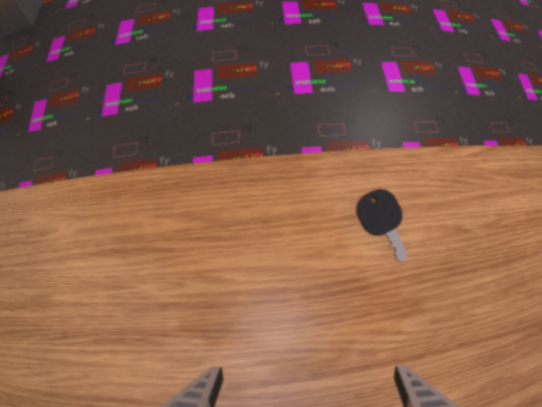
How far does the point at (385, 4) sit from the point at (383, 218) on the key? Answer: 1655mm
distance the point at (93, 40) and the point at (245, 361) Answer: 1692mm
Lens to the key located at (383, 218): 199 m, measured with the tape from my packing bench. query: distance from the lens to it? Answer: About 199mm, going by the photo. Is 199 m a typo?
